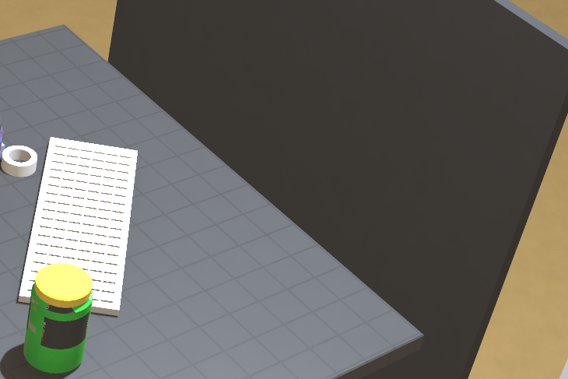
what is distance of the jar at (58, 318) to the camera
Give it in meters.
Close to 1.8 metres.
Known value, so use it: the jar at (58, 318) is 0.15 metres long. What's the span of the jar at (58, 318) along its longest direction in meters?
Using the given value, 0.15 metres.
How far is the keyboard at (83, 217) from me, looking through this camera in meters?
That's 2.3 metres.
